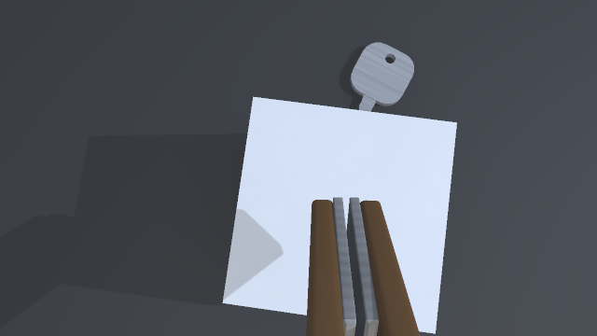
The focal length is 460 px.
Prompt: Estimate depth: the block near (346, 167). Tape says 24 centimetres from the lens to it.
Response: 24 centimetres

